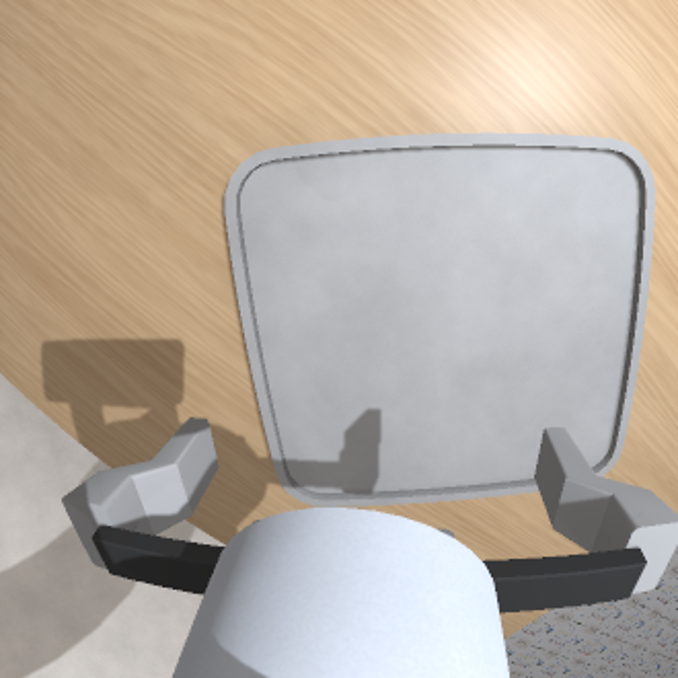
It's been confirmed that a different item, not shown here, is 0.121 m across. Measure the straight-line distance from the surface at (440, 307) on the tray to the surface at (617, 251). About 0.115 m
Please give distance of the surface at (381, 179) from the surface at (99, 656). About 0.559 m
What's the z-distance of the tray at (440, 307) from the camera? About 0.262 m
